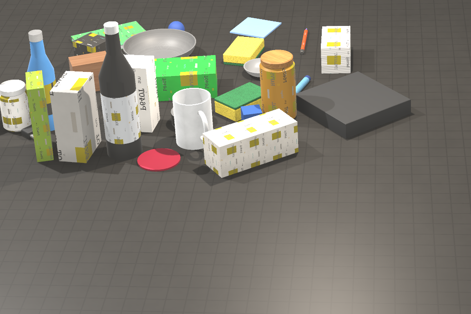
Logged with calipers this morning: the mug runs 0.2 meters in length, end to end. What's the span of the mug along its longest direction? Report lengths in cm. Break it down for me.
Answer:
Actual span ≈ 20.0 cm (from the question)
No estimate is needed, so the answer is 20.0 cm.
